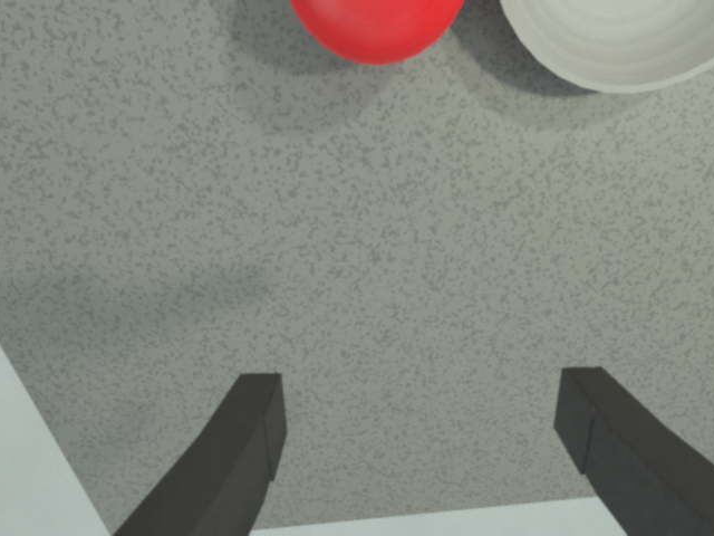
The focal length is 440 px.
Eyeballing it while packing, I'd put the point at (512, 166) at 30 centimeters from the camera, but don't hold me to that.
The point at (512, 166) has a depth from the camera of 22 centimeters.
